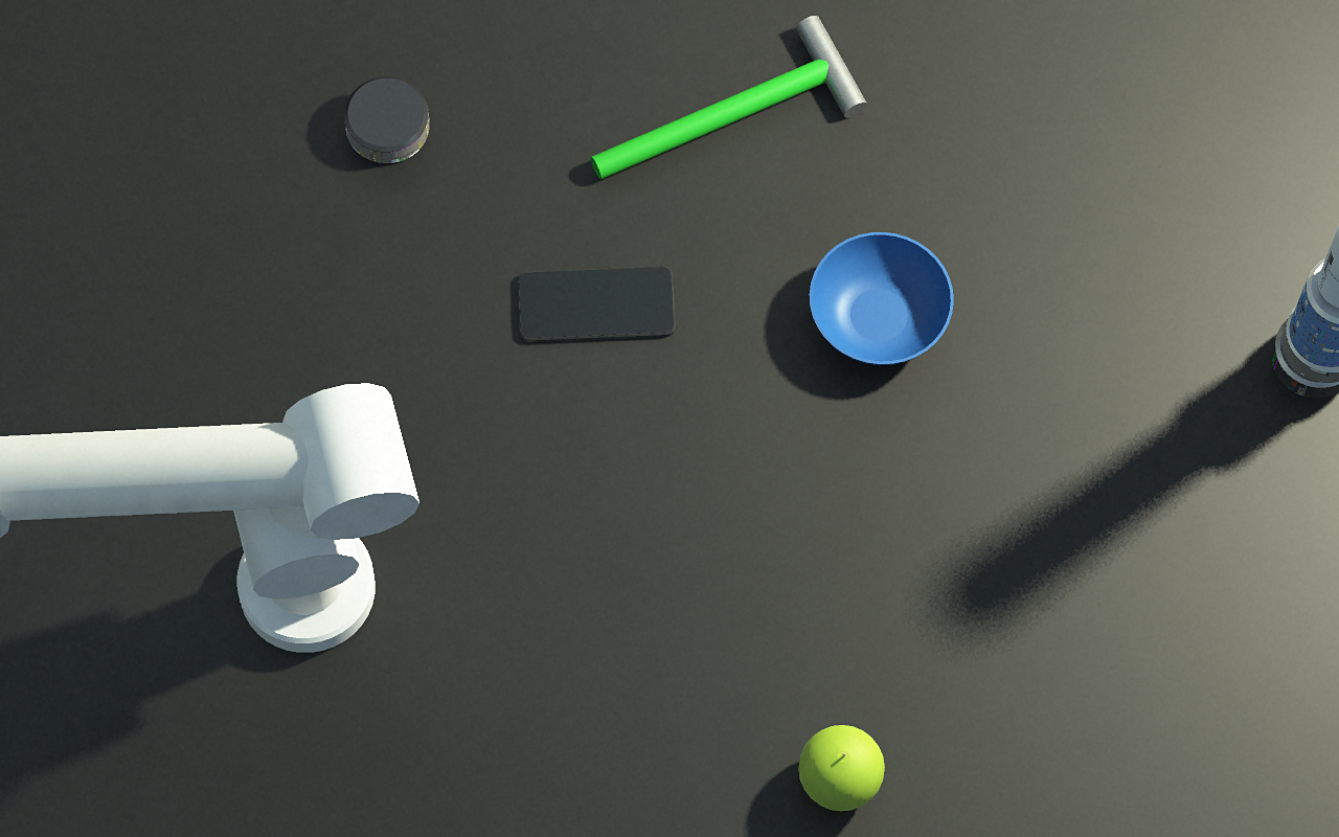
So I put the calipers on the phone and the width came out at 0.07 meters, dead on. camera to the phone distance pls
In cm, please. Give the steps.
Physical span = 7.0 cm (your figure)
Opposite edges: (594, 269), (597, 339)
Apparent span = √((597 - 594)² + (339 - 269)²) = 70 px
Focal length ≈ 3910 px
Distance = focal length · physical span / apparent span = 3910 · 7.0 / 70 = 391.0 cm
